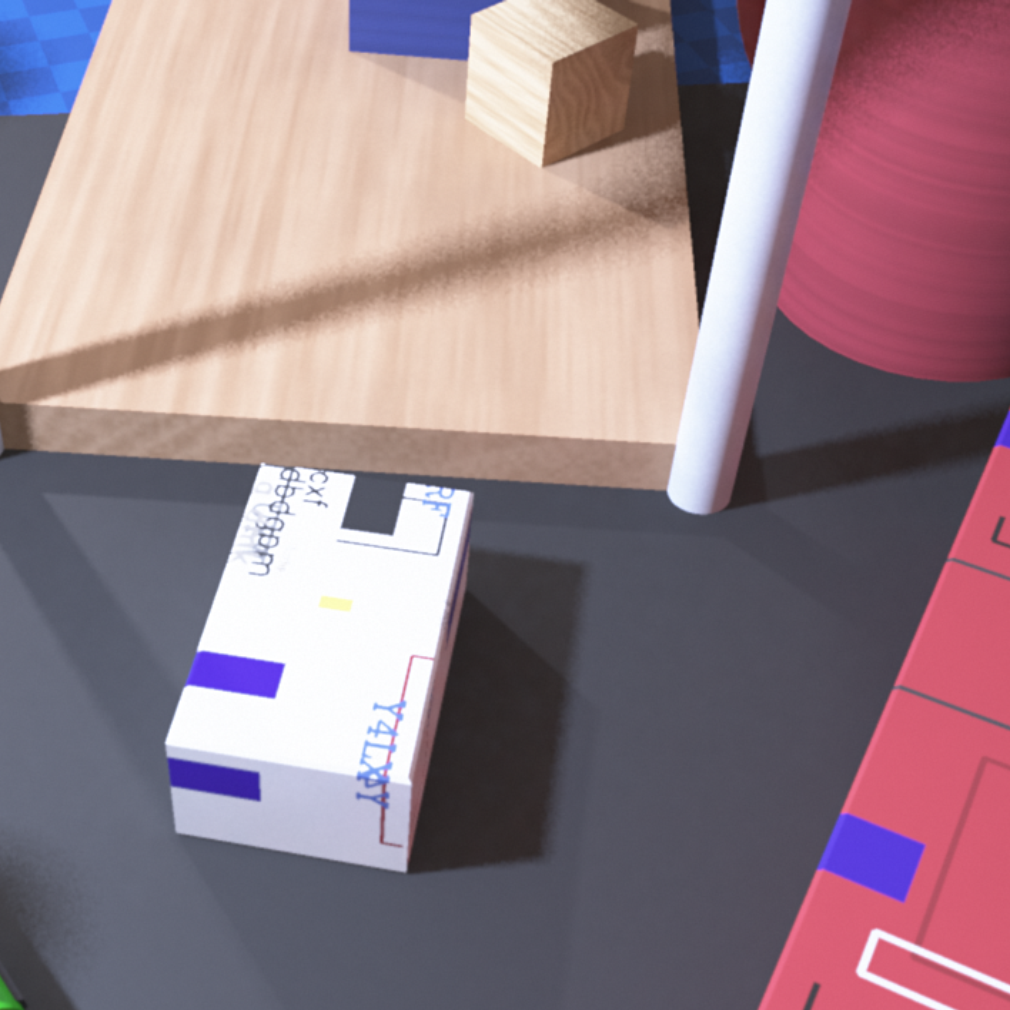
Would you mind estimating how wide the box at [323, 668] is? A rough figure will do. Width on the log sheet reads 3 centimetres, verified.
3 centimetres.

